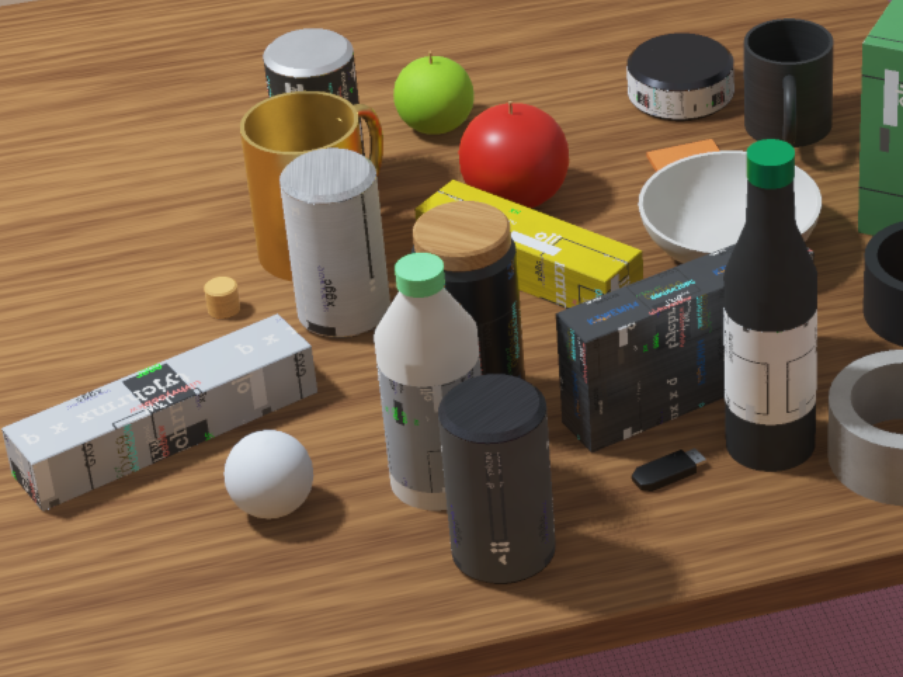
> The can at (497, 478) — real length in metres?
around 0.13 m
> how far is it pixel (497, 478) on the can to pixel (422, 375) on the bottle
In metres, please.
around 0.09 m
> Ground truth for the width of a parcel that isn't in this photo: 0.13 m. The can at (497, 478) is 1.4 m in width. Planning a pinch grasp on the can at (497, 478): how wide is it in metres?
About 0.06 m, going by the photo. Is 1.4 m a typo?
